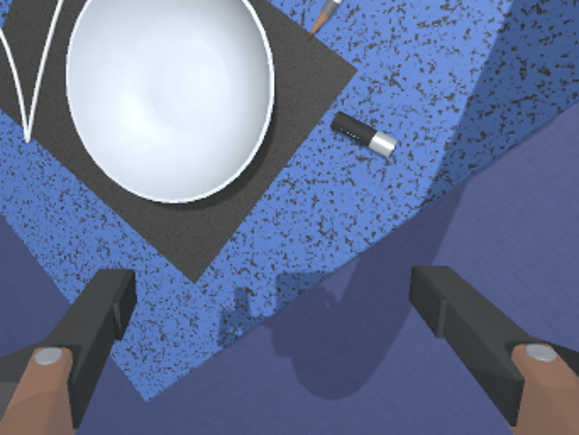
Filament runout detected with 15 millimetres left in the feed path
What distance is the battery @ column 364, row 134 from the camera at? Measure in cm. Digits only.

39

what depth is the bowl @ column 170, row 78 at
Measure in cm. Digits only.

43.4

